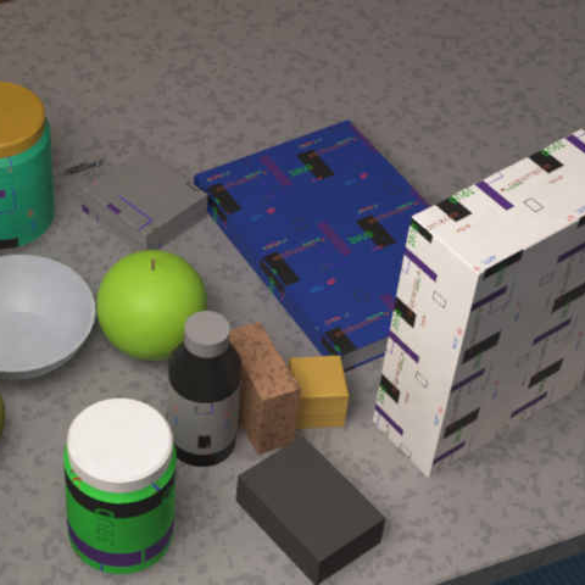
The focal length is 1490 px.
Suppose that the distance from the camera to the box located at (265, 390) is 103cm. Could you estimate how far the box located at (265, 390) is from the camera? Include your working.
Distance ≈ 103.0 cm (from the question)
No estimate is needed, so the answer is 103.0 cm.
